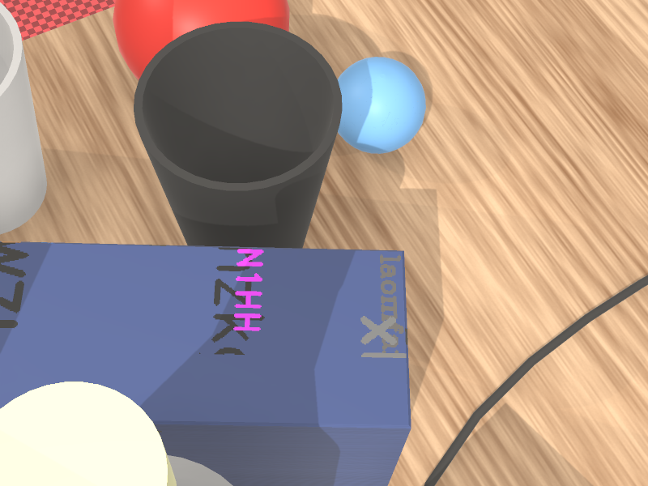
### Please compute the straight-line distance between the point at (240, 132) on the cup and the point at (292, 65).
50 millimeters

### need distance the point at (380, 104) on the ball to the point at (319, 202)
52 millimeters

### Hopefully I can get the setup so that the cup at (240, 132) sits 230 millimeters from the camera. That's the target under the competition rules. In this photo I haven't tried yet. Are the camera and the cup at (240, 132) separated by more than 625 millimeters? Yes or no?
no

